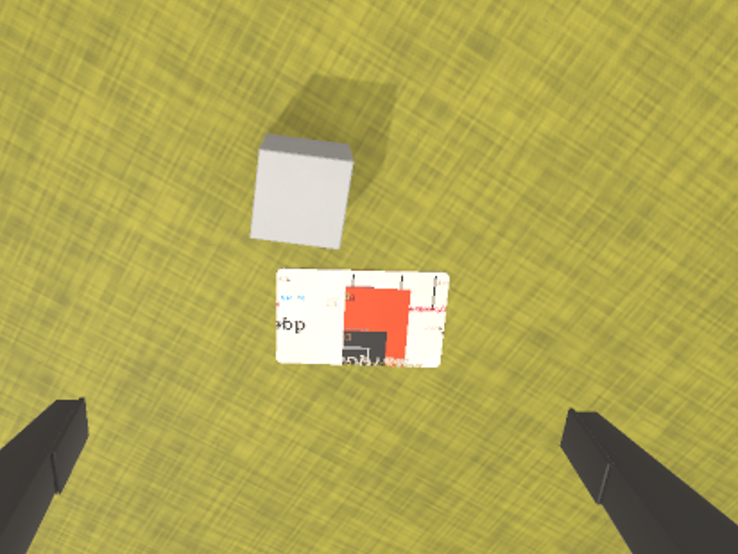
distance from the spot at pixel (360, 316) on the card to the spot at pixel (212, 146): 4.5 inches
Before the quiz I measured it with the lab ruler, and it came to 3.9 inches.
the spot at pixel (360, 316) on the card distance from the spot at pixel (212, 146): 3.9 inches
